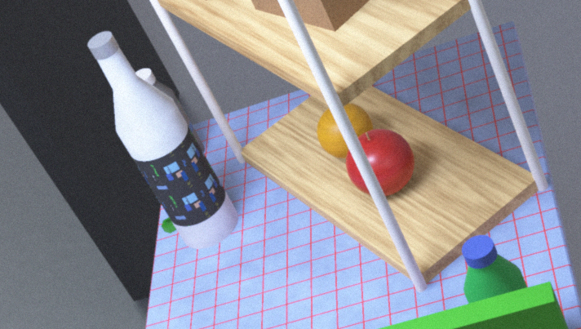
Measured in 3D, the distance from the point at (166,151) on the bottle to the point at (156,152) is 0.01 metres.
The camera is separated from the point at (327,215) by 1.54 metres.
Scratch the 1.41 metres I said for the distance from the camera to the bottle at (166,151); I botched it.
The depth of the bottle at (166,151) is 1.51 metres.
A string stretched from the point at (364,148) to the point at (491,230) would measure 0.17 metres.
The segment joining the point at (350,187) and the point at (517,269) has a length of 0.38 metres.
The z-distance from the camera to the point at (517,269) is 1.21 metres.
